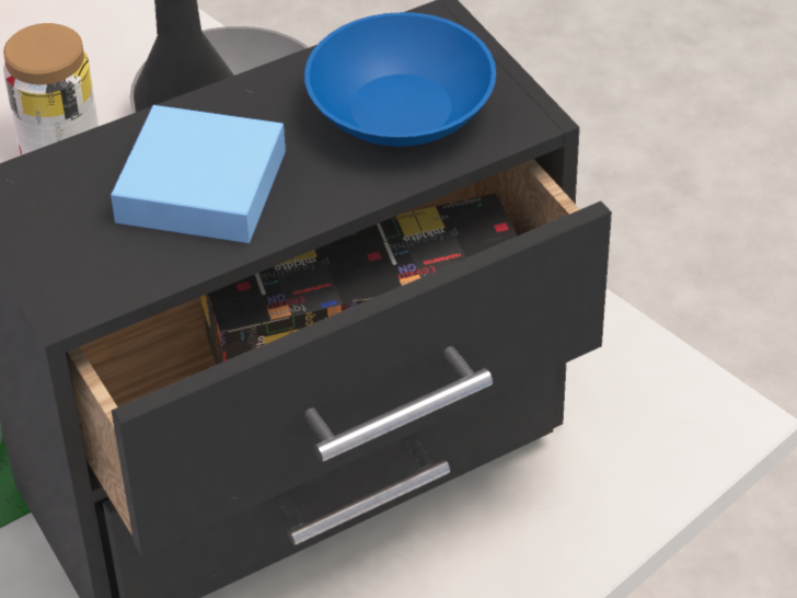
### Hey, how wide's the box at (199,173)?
Around 0.09 meters.

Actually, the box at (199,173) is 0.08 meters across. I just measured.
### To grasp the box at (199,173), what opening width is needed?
0.08 meters.

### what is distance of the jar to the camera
Around 1.49 meters.

